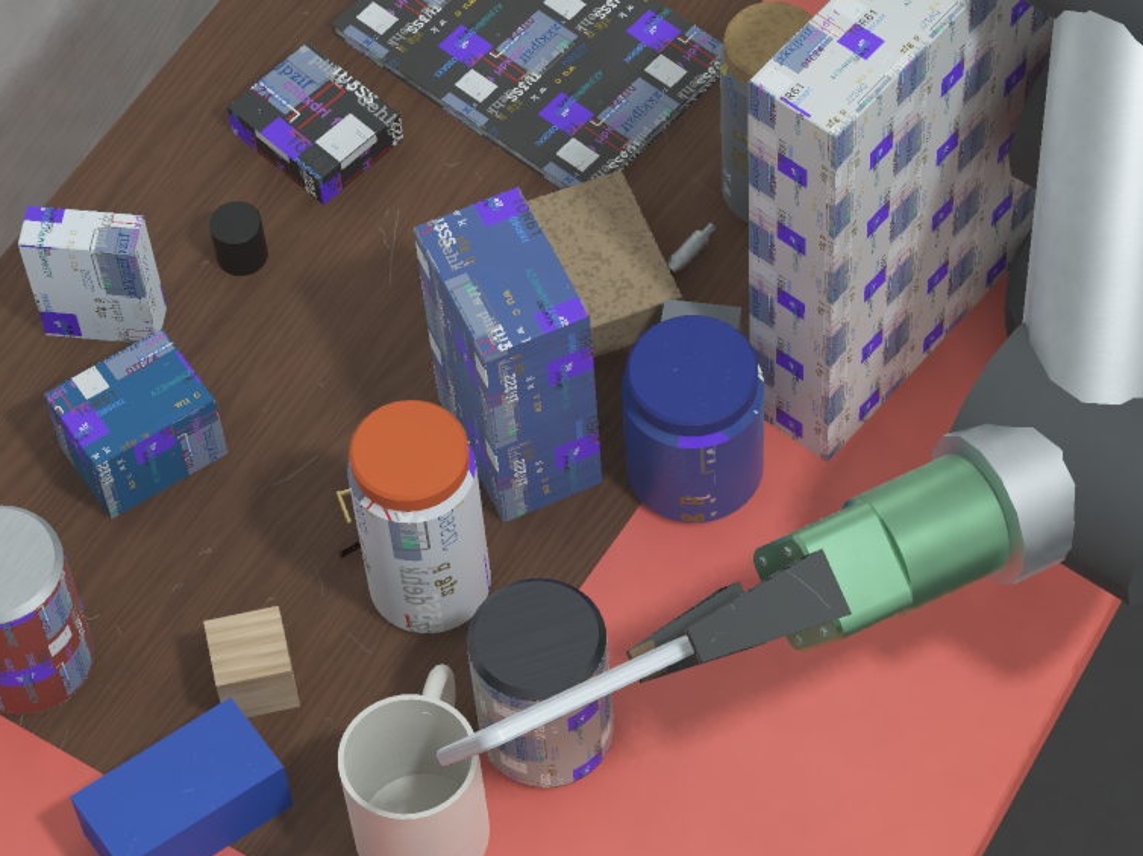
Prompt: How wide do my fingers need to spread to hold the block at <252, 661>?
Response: Edge to edge, the block at <252, 661> spans 0.04 metres.

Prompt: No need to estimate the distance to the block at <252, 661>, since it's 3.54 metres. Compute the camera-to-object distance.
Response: The camera sees the block at <252, 661> at a depth of 3.54 metres.

